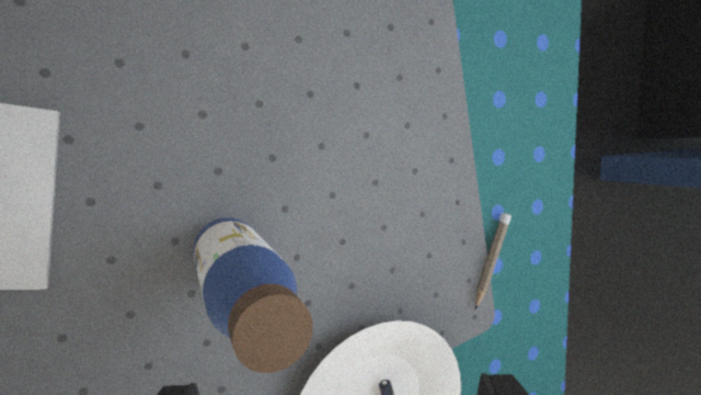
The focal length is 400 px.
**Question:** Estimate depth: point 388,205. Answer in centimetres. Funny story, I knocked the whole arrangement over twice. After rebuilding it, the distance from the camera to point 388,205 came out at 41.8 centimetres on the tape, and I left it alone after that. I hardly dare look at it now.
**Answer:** 41.8 centimetres.

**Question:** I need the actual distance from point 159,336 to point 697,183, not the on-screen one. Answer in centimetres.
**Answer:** It comes to 208.7 centimetres.

